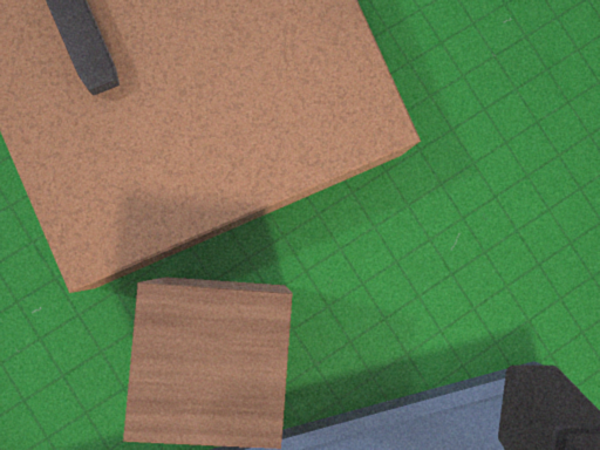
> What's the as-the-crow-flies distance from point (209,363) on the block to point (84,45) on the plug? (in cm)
10.8
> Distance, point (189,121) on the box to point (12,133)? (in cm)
5.7
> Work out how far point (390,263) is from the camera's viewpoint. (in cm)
20.4
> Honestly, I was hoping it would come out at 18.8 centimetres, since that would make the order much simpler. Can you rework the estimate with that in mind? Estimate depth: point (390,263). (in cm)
20.4
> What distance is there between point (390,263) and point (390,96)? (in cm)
6.4
